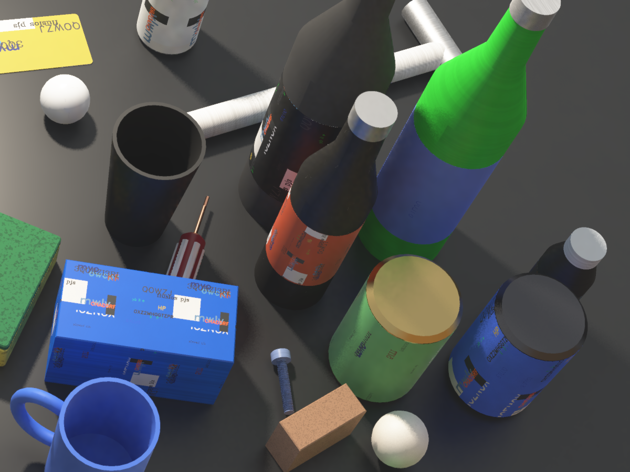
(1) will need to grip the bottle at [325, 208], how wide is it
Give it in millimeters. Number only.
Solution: 59
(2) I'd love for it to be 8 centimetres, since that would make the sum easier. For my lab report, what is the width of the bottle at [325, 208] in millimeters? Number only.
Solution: 59
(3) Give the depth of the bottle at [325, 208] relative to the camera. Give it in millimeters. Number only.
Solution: 1012
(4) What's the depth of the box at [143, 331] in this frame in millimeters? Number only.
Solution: 1003
